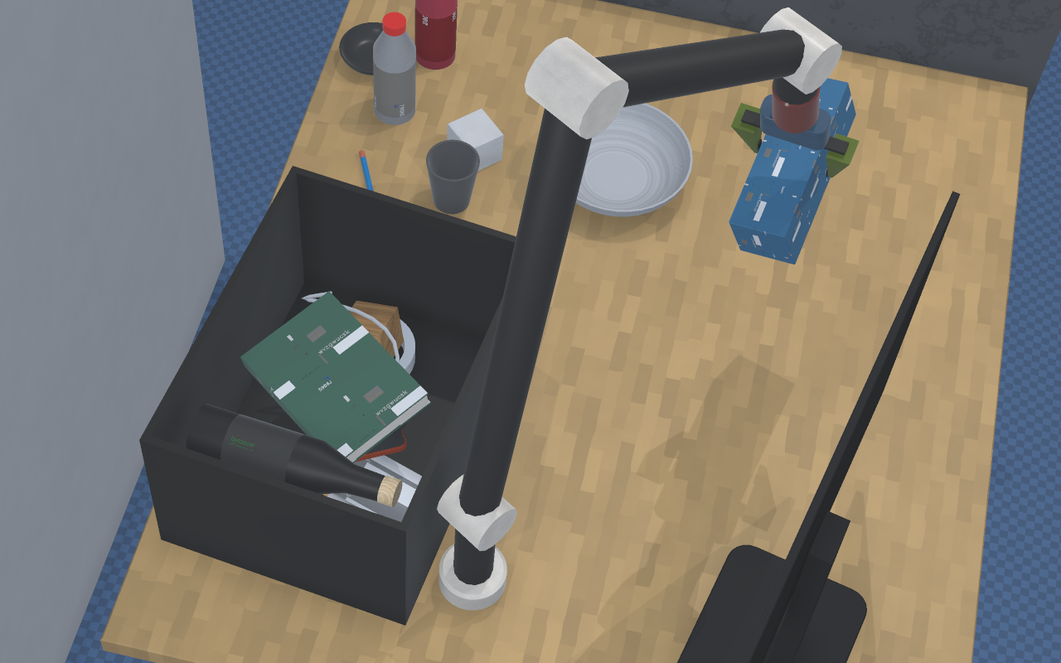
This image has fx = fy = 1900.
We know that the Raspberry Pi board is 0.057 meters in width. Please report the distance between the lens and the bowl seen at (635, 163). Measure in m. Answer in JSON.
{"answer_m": 2.5}
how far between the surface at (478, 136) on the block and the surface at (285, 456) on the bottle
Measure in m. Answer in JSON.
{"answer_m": 0.6}
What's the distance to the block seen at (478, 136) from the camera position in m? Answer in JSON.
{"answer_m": 2.5}
